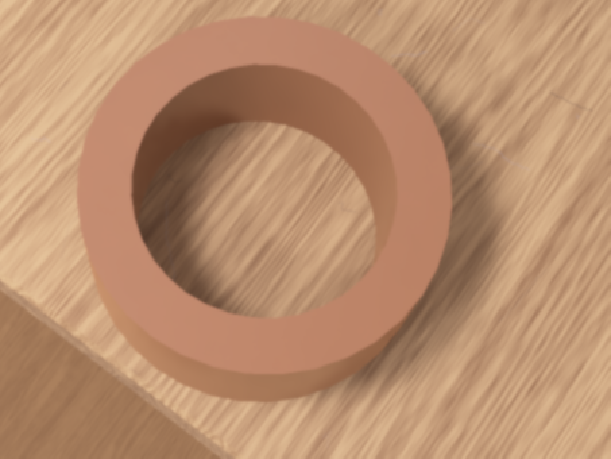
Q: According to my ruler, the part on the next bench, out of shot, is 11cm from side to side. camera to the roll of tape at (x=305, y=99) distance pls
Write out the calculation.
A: True size: about 10.6 cm
Endpoints: (102, 102), (412, 308)
Size in pixels = sqrt((412 - 102)^2 + (308 - 102)^2) = 372 px
Focal length: about 1380 px
Distance from the camera = focal length * true size / size in pixels = 1380 * 10.6 / 372 = 39.3 cm
